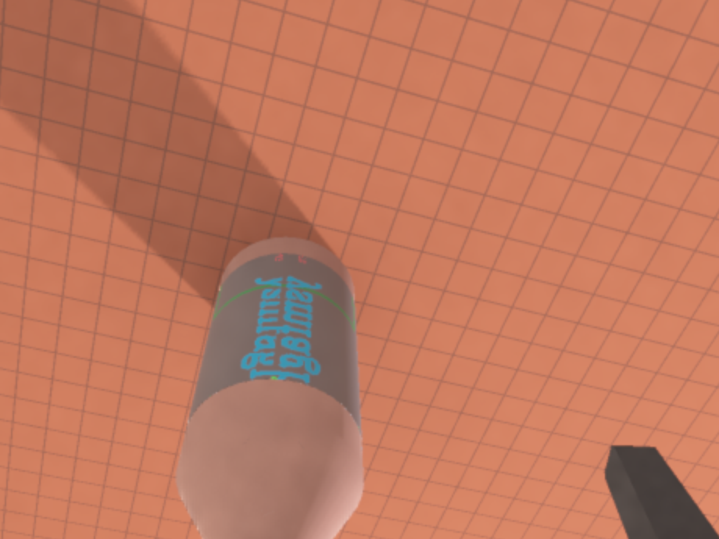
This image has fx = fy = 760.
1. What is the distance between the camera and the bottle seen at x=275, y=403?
around 0.247 m
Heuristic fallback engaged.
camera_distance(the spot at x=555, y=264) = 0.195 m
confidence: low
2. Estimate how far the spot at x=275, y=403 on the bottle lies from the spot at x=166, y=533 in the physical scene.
around 0.24 m
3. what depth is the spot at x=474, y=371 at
around 0.386 m
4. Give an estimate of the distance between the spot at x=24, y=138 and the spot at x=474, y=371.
around 0.236 m
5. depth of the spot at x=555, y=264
around 0.355 m
